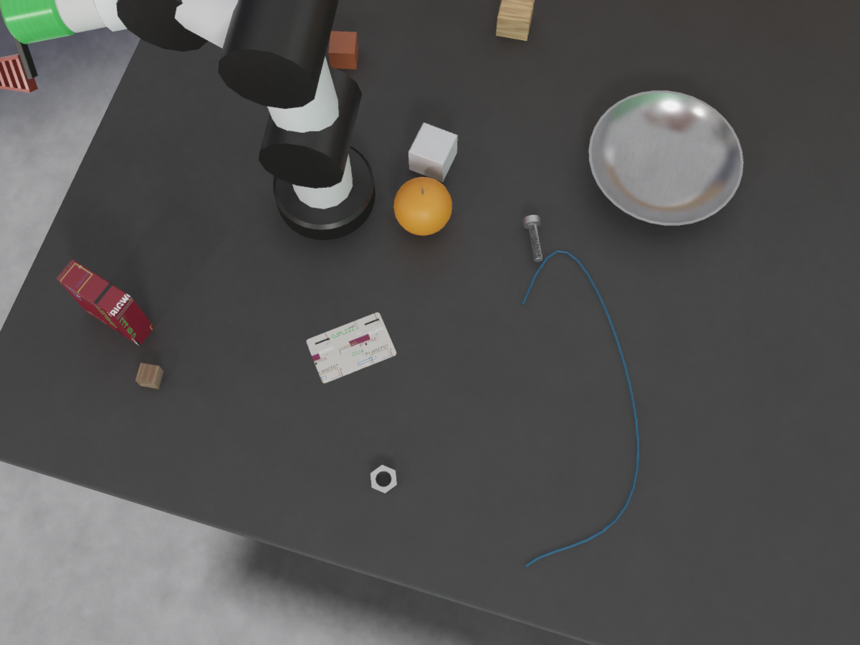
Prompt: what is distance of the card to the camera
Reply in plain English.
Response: Around 1090 millimeters.

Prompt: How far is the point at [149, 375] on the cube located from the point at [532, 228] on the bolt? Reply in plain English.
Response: Close to 447 millimeters.

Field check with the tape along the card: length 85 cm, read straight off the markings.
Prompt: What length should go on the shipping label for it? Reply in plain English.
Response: I think there's been a mix-up: it looks like 85 millimeters, not 85 cm.

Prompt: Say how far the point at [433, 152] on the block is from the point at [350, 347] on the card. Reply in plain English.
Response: Around 239 millimeters.

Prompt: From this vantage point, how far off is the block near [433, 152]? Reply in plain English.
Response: I'd estimate 1127 millimeters.

